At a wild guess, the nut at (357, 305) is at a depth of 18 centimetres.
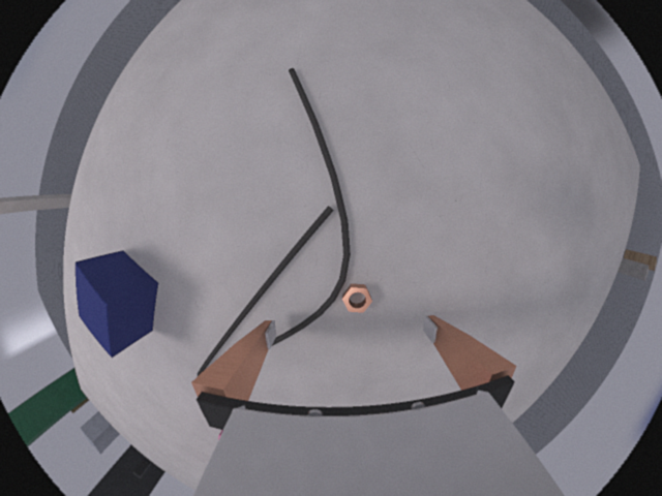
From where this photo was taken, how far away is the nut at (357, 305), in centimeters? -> 14
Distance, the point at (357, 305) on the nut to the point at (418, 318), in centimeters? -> 4.5
